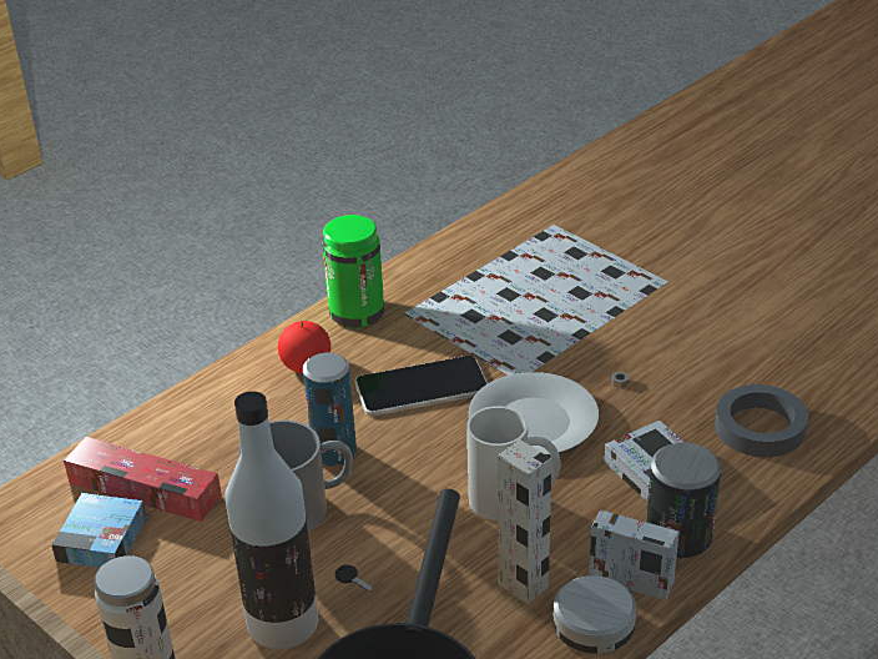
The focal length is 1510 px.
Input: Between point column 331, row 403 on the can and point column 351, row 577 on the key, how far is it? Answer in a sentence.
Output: Between point column 351, row 577 on the key and point column 331, row 403 on the can, the distance is 0.21 m.
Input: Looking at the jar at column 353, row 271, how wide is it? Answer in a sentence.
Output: The jar at column 353, row 271 has a width of 0.07 m.
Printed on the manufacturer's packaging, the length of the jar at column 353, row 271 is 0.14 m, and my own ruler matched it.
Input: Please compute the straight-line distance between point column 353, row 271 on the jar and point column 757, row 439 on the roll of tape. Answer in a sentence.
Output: A straight line from point column 353, row 271 on the jar to point column 757, row 439 on the roll of tape would be 0.53 m long.
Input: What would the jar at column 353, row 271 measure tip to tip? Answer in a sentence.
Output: Along its longest axis, the jar at column 353, row 271 measures 0.14 m.
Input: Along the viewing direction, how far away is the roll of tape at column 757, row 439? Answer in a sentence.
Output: The roll of tape at column 757, row 439 has a depth from the camera of 1.68 m.
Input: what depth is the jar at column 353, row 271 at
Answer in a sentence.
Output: The distance between the lens and the jar at column 353, row 271 is 1.84 m.
